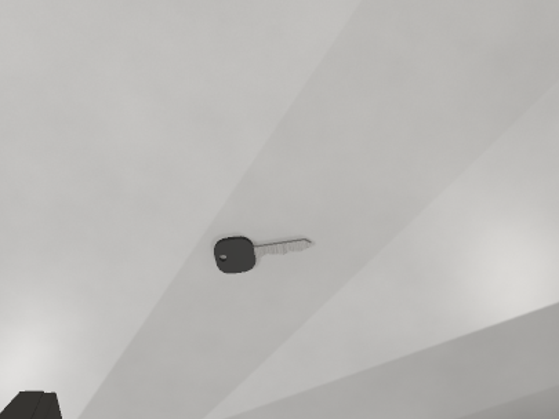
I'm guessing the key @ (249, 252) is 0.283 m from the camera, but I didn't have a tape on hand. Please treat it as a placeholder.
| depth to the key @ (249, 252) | 0.351 m |
